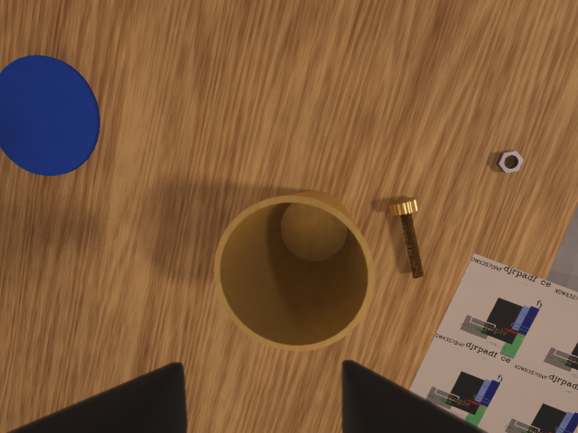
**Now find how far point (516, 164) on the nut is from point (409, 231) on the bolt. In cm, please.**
~7.8 centimeters

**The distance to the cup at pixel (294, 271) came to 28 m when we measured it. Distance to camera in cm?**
28 m can't be right. It looks like about 27.7 centimeters.

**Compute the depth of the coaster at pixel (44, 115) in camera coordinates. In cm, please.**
~30.9 centimeters

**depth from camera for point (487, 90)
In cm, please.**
~26.4 centimeters

